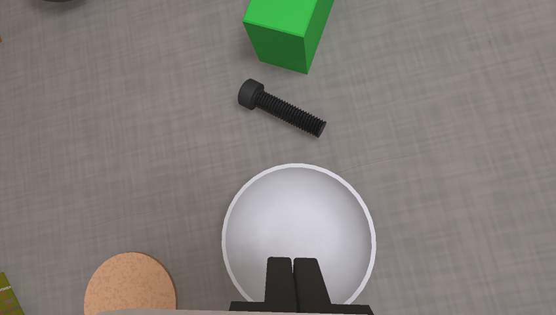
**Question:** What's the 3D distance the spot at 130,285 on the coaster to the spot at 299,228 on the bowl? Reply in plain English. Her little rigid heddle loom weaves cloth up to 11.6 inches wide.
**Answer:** The 3D distance between the spot at 130,285 on the coaster and the spot at 299,228 on the bowl comes to 6.2 inches.

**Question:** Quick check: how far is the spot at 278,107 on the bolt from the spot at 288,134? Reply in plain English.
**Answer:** Taking depth into account, the spot at 278,107 on the bolt and the spot at 288,134 are 1.1 inches apart.

